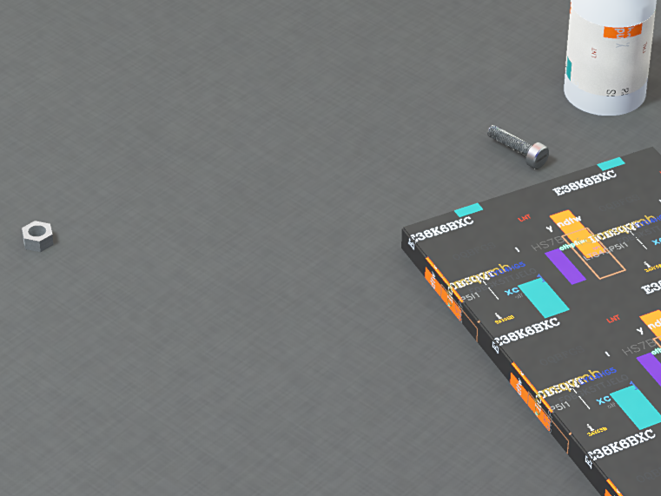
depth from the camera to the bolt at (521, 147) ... 54.5 in
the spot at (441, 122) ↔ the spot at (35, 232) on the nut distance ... 10.3 in
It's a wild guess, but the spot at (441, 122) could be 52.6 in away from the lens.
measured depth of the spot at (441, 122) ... 55.9 in
